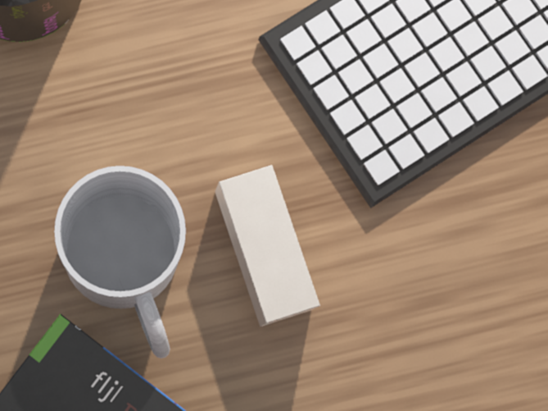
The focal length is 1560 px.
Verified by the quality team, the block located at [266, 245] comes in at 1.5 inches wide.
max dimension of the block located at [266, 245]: 3.6 inches
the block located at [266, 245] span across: 1.5 inches
